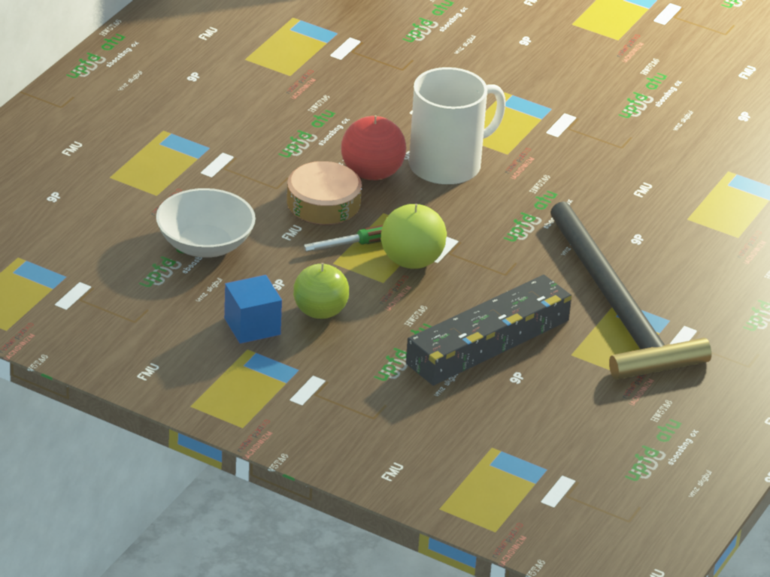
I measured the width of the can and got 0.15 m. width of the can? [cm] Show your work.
Real size ≈ 15.0 cm (given)
Answer: 15.0 cm
